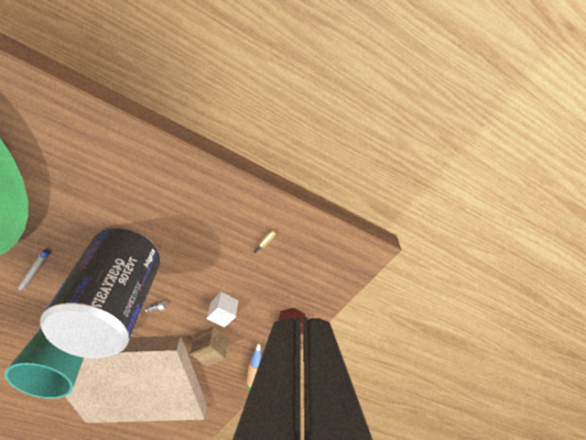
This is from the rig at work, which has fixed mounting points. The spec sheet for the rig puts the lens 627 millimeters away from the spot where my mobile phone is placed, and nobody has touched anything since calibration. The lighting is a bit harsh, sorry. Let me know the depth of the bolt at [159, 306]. 461 millimeters
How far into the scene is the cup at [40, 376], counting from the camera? 438 millimeters
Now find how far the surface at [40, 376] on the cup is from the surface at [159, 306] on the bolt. 150 millimeters
